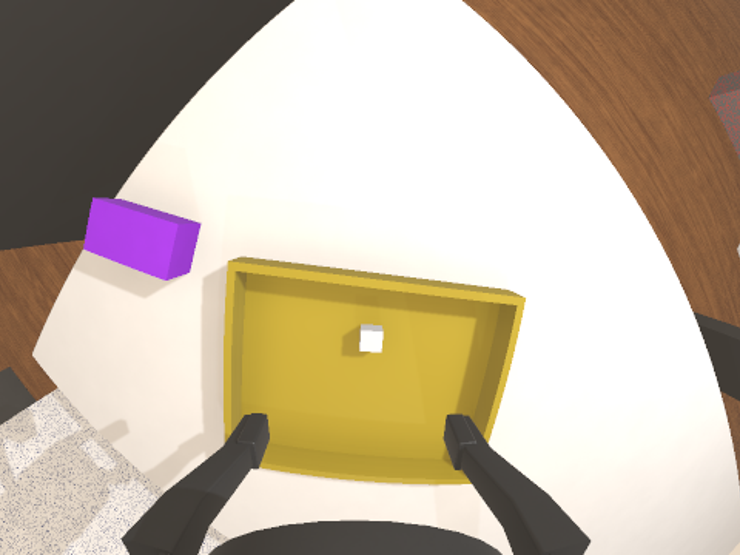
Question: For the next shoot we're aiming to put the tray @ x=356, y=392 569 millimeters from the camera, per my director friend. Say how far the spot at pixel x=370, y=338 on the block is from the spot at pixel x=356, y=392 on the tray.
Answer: 65 millimeters

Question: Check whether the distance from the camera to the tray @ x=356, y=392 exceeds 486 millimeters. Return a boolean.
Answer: false

